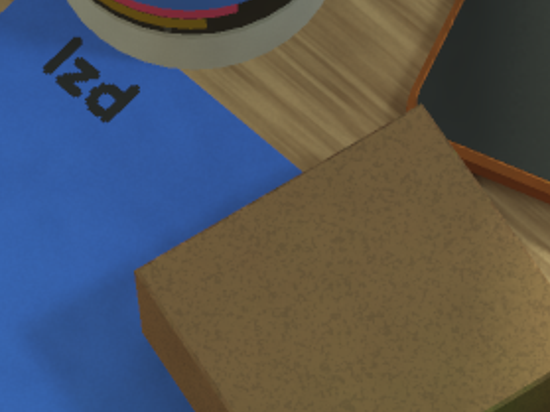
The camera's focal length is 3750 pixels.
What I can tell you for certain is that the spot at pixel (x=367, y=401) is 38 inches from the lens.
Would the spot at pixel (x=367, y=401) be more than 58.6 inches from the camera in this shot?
No
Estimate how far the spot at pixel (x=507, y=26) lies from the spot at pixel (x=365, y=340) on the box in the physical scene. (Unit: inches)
It comes to 4.7 inches.
